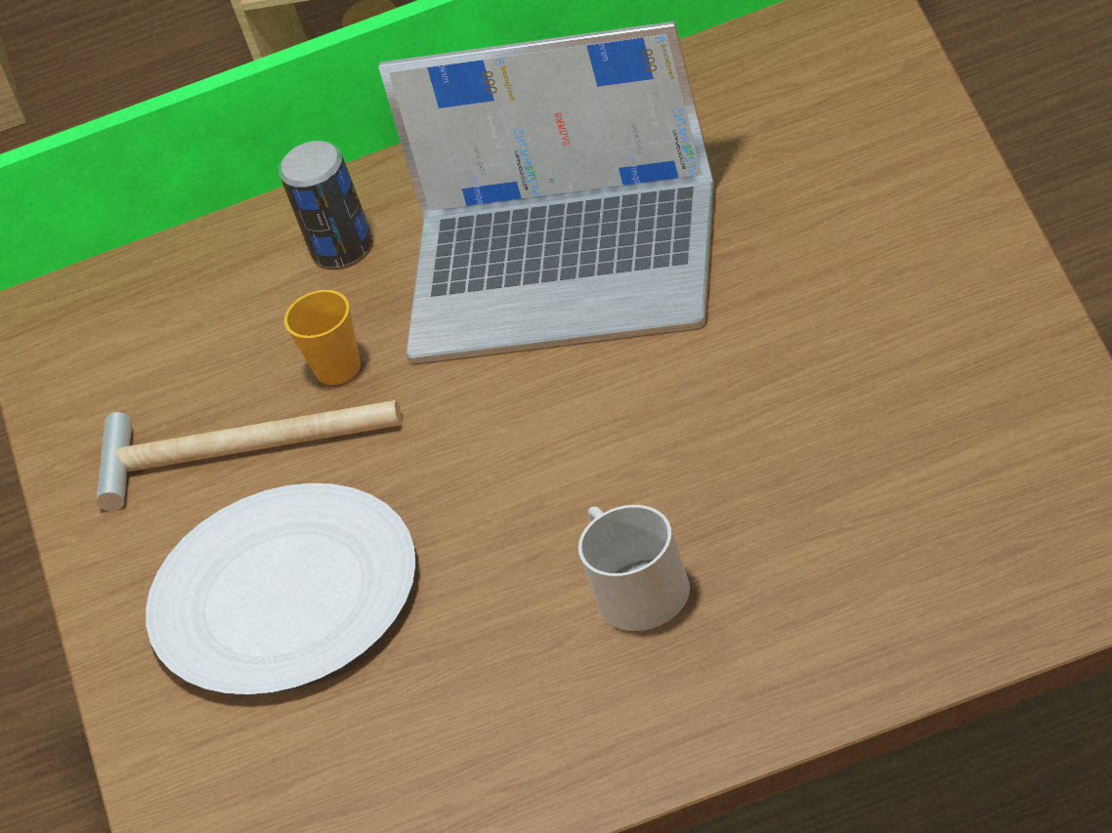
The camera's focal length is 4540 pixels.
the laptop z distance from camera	458 cm
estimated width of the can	6 cm
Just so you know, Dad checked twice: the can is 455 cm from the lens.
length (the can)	13 cm
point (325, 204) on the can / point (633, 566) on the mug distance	57 cm
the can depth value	455 cm
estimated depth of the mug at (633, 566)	422 cm
